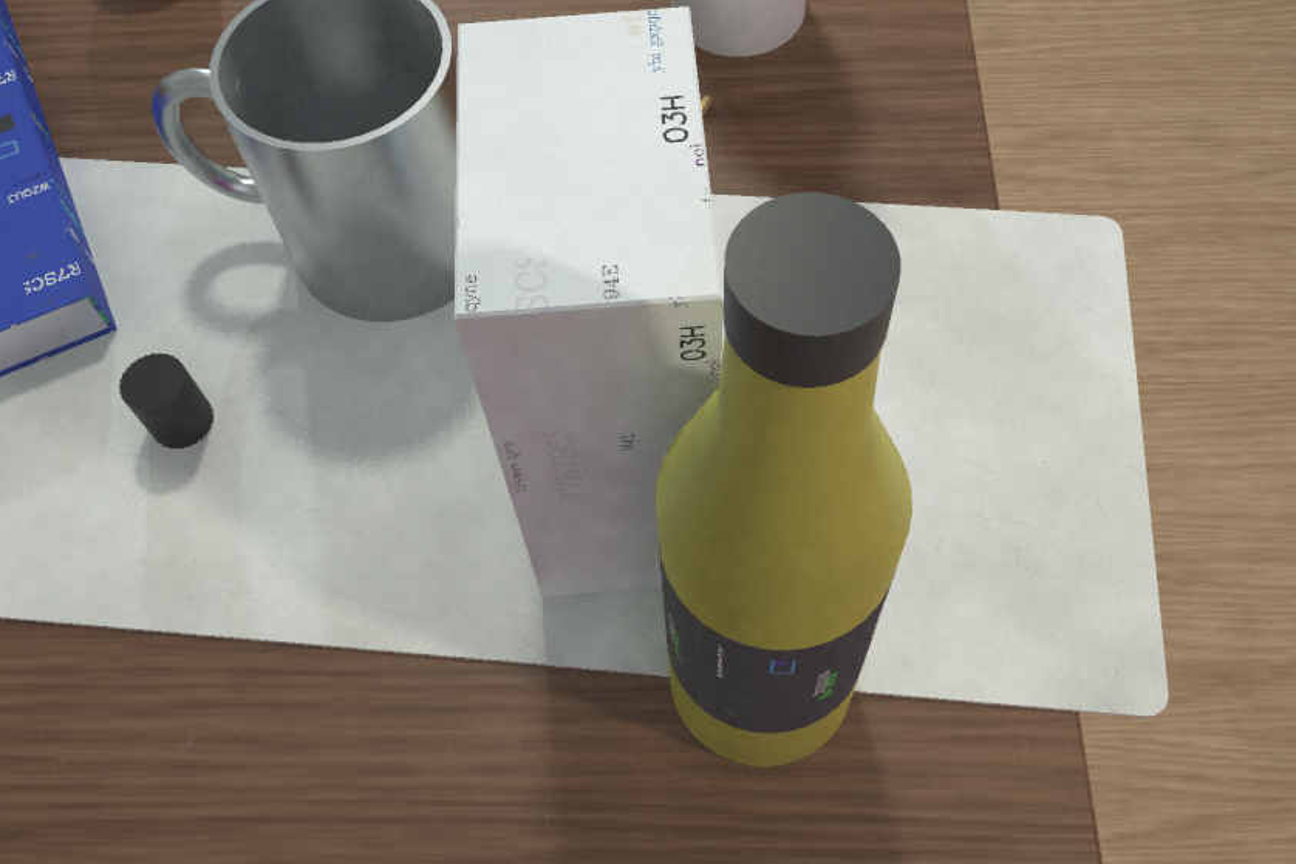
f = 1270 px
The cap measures 2.3 centimeters across.
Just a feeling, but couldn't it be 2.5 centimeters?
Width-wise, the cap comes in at 2.3 centimeters.
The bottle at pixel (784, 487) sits 25.5 centimeters from the camera.
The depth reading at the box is 28.5 centimeters.
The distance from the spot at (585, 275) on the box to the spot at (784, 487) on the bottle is 6.9 centimeters.
